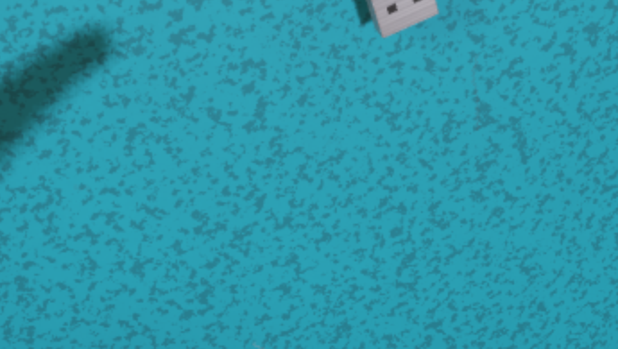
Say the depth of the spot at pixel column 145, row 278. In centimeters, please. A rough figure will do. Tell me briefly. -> 26cm or so.
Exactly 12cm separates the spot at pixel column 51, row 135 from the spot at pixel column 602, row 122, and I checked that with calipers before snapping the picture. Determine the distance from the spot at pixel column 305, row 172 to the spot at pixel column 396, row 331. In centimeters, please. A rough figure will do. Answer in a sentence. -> I get 6cm.
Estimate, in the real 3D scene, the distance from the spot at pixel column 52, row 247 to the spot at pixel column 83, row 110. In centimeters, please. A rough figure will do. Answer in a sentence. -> It comes to 3cm.
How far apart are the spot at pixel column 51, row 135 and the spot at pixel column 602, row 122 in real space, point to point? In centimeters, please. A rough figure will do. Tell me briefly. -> Straight line: 12cm.
